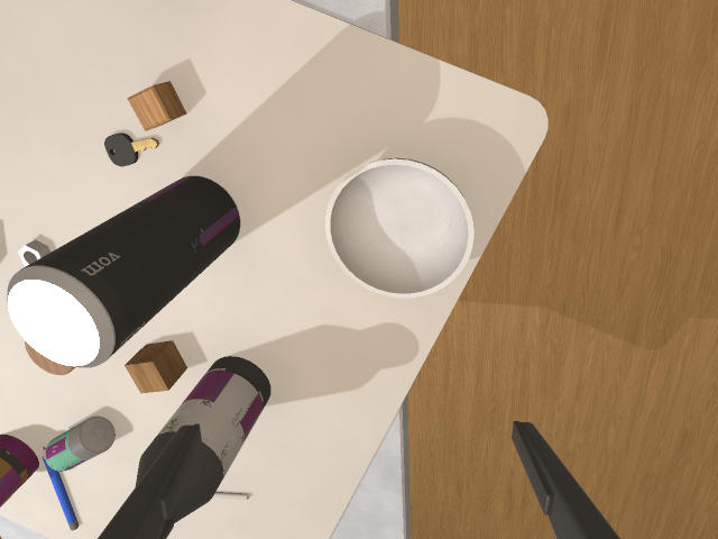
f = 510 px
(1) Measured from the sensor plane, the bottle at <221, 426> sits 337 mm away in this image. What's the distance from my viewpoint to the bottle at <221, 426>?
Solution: 337 mm.
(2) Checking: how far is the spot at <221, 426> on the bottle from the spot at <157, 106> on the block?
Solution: Approximately 204 mm.
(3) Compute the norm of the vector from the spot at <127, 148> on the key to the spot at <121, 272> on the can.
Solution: Approximately 129 mm.
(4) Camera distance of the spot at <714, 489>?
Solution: Approximately 1398 mm.
